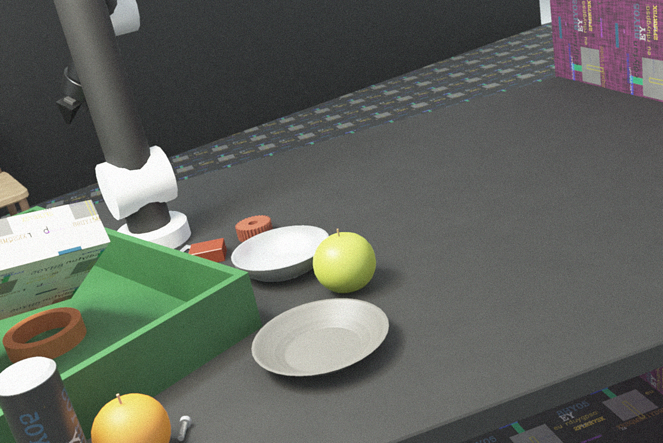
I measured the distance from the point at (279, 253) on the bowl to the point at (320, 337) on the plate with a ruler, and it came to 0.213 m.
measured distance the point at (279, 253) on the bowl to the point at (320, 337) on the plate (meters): 0.213
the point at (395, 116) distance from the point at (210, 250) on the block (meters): 2.762
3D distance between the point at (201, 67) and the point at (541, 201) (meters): 3.029
